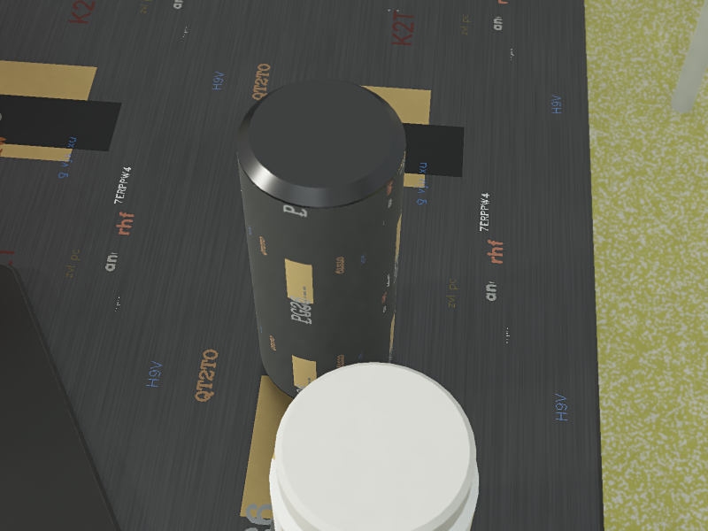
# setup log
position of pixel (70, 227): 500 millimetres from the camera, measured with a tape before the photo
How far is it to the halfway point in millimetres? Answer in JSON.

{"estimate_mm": 250}

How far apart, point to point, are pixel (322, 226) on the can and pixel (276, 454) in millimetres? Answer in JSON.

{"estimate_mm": 73}

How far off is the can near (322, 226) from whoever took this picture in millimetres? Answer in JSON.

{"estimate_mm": 351}

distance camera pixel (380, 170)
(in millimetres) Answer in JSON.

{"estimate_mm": 348}

